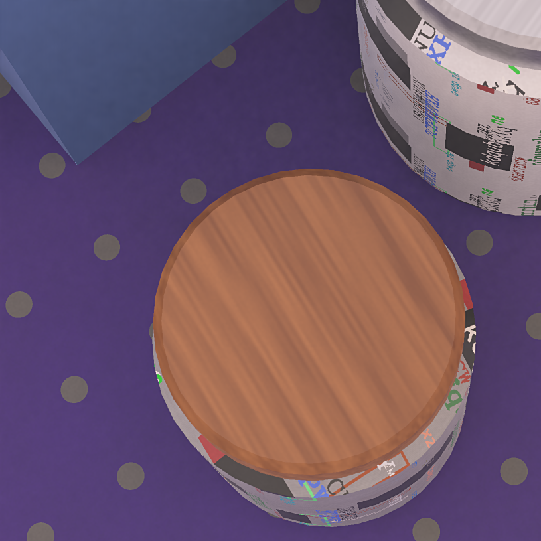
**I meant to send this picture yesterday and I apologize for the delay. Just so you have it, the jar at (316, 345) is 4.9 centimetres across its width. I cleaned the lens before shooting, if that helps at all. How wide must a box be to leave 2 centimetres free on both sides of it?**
8.9 centimetres

